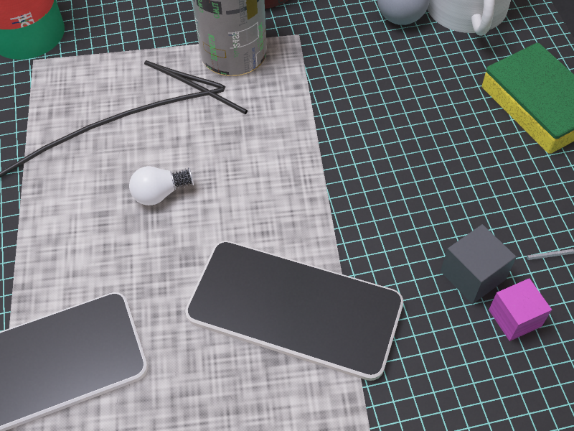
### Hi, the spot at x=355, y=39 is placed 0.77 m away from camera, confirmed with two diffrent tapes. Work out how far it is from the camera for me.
0.77 m

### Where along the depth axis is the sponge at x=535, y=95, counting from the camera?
0.689 m

